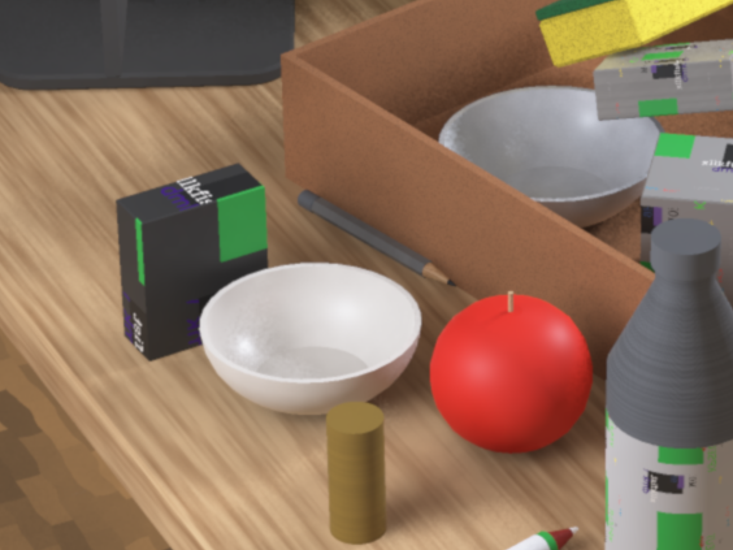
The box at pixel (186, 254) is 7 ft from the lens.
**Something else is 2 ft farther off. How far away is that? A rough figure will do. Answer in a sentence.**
Going by the figure you gave, it's 9 ft.

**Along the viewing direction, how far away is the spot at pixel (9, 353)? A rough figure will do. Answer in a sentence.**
Relative to the camera, the spot at pixel (9, 353) sits at a depth of 11 ft.

